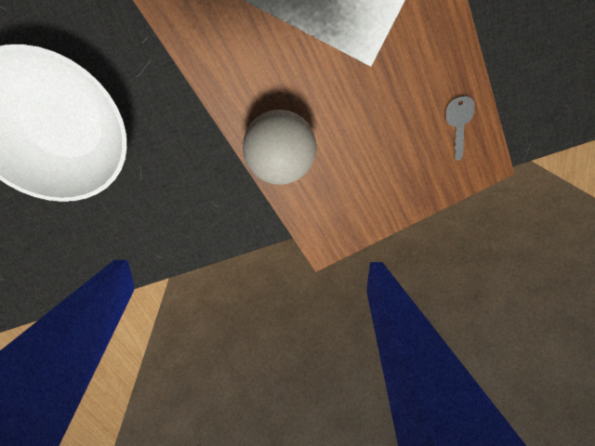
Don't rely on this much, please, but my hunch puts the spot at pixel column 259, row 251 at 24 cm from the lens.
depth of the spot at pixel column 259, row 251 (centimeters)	95.6
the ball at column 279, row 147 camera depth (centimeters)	27
